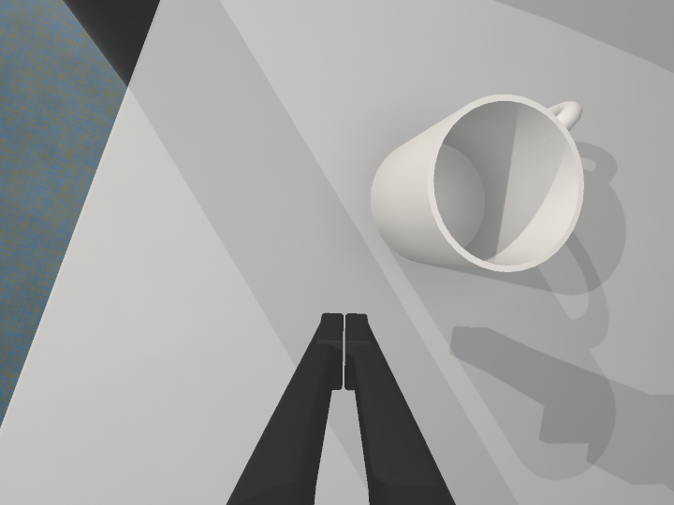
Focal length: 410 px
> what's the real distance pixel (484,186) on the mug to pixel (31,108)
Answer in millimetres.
1043 millimetres
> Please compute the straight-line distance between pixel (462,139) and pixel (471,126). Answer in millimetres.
23 millimetres
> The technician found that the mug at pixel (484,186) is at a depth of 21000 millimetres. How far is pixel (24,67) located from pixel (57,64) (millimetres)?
66 millimetres
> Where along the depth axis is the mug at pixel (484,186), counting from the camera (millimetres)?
Roughly 270 millimetres. The 21000 millimetres figure must have the wrong number or unit.
